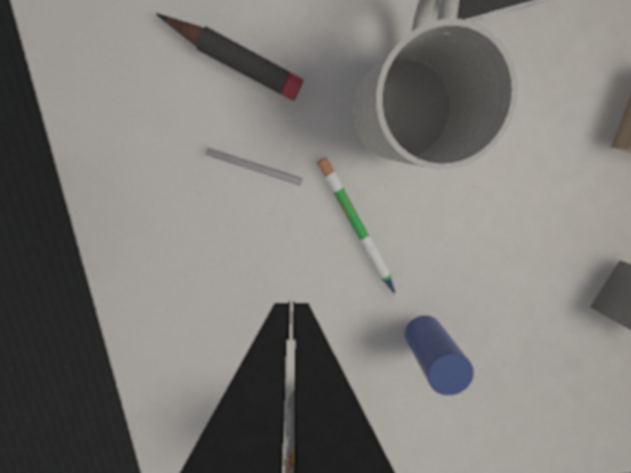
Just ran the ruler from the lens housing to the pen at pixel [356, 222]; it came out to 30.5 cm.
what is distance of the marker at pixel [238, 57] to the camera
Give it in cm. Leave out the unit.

27.1

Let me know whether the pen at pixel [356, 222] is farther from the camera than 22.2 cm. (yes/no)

yes

